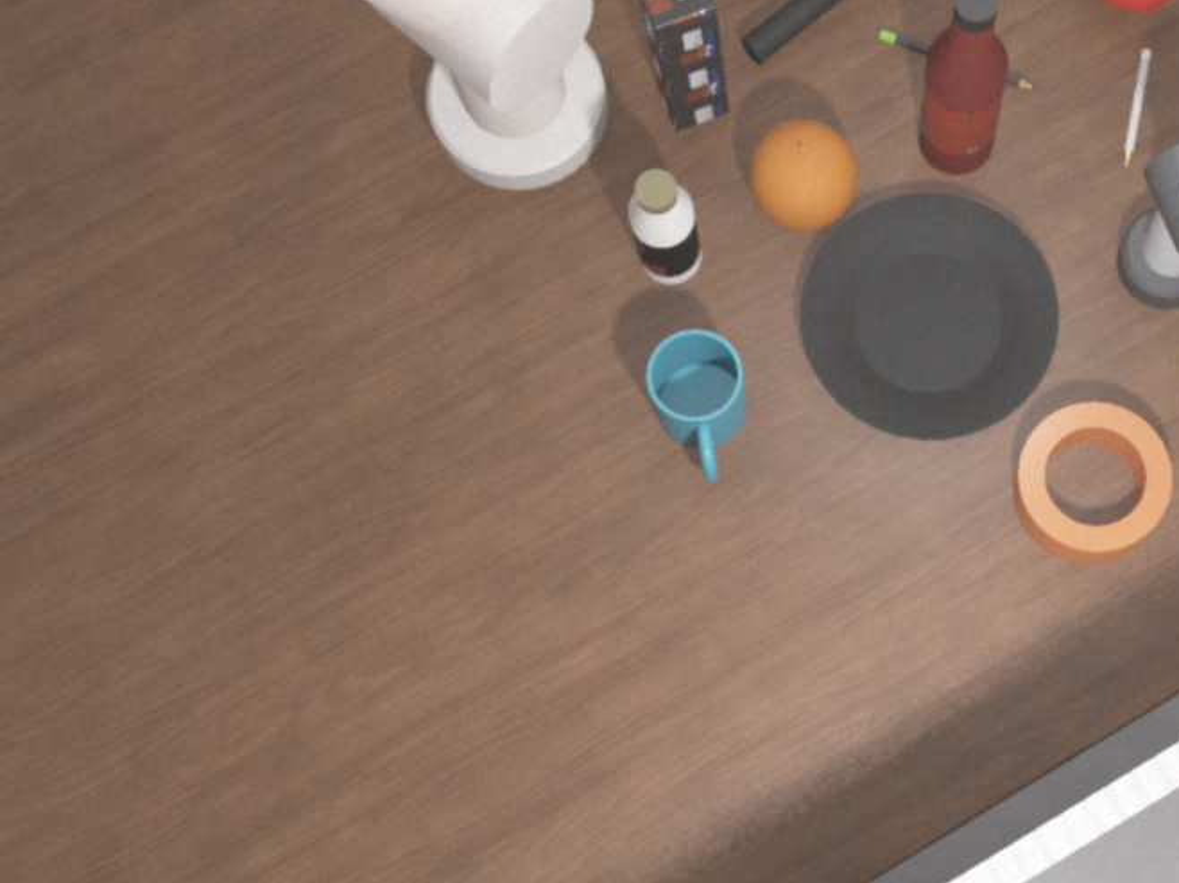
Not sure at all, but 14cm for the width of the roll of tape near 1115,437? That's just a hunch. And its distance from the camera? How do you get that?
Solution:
Actual size ≈ 11.2 cm
Edges: (1023, 449), (1159, 517)
Apparent size = sqrt((1159 - 1023)^2 + (517 - 449)^2) = 152 px
Focal length ≈ 1970 px
Depth = focal length * actual size / apparent size = 1970 * 11.2 / 152 = 145.2 cm
